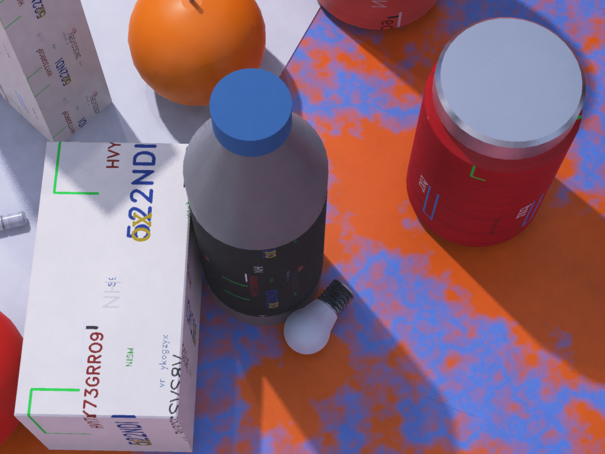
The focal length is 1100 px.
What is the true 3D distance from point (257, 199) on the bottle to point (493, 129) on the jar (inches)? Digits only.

4.3

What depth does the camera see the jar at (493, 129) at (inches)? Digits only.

18.2

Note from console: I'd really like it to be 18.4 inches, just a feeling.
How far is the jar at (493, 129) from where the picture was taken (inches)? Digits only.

18.2

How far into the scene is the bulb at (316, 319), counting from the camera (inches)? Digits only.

20.7

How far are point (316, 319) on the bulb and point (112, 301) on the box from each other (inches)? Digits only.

4.1

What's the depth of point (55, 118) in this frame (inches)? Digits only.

22

